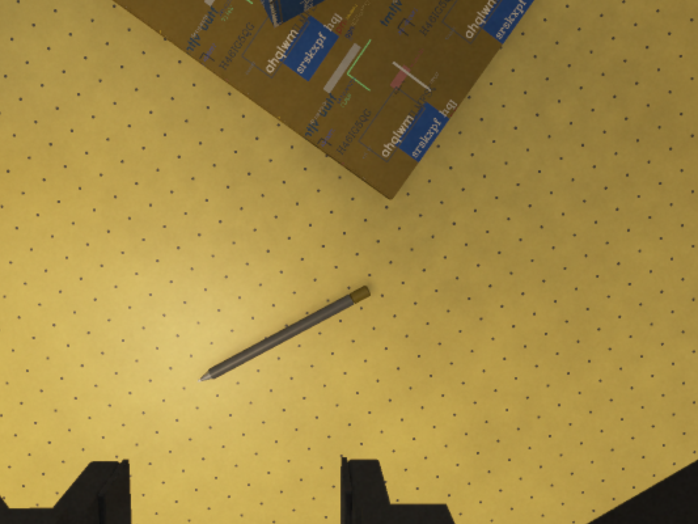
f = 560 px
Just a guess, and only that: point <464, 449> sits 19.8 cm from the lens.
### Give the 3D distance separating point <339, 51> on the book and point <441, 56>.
6 cm

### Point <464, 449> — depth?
37.3 cm

